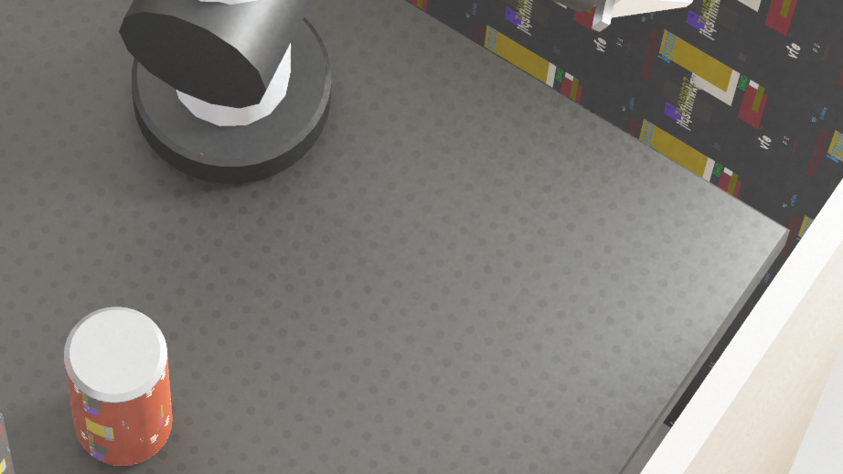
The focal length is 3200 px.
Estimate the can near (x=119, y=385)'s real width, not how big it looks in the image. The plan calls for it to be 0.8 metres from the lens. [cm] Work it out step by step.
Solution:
Depth ≈ 203.9 cm
Edge pixels: (69, 390), (168, 382)
Apparent size = √((168 - 69)² + (390 - 382)²) = 99 px
Physical size = depth · apparent size / focal length = 203.9 · 99 / 3200 = 6.3 cm
